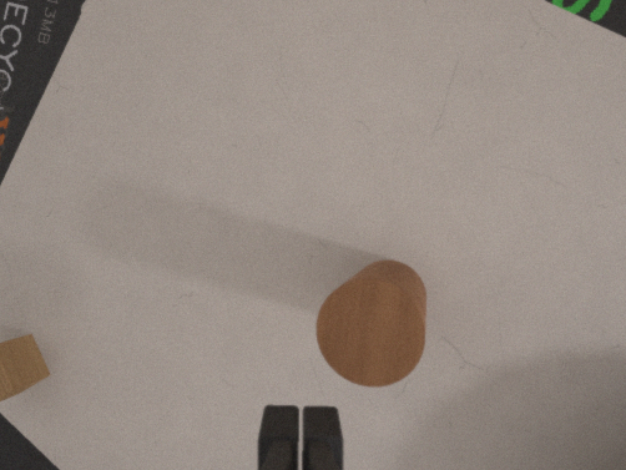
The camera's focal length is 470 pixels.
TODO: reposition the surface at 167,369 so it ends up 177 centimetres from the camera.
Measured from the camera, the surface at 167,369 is 23.1 centimetres away.
